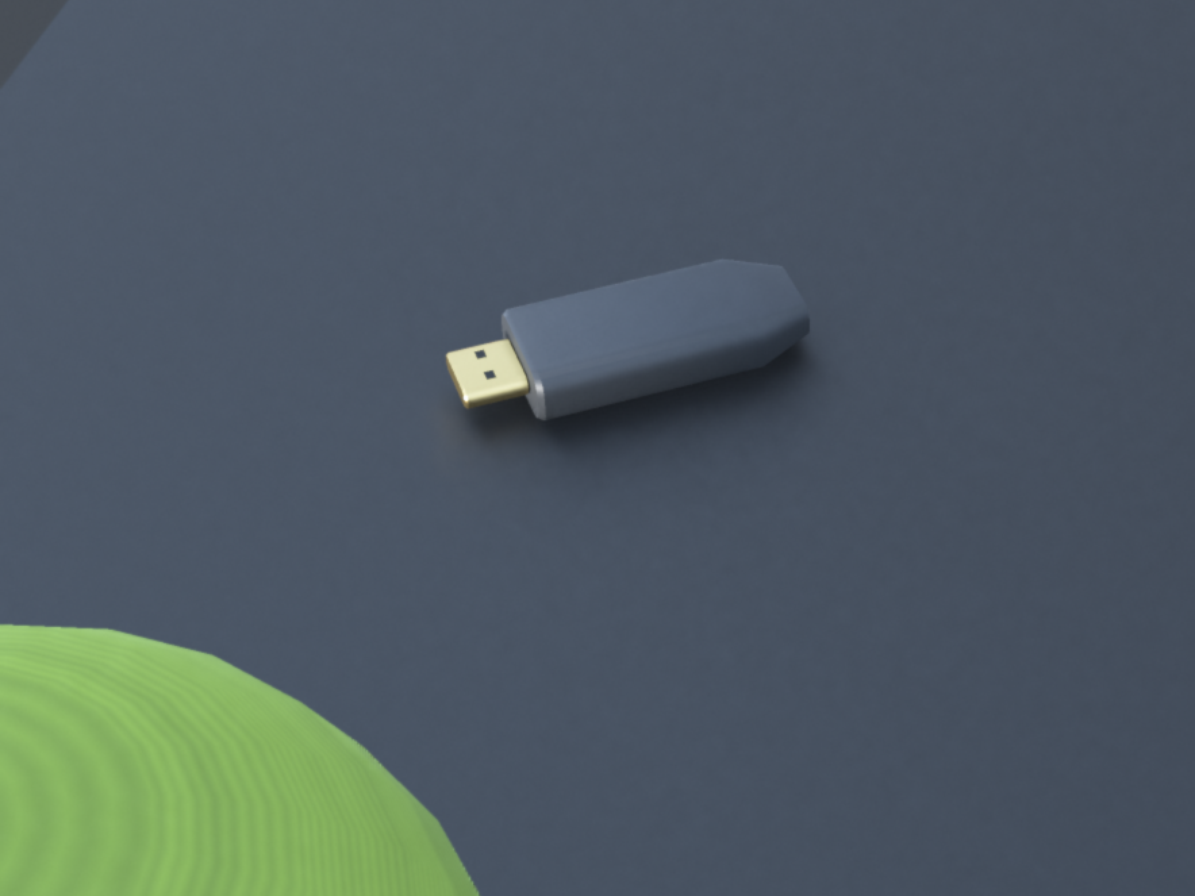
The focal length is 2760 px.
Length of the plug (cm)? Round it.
4 cm
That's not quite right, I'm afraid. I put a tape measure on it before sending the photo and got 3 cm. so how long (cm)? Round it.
3 cm
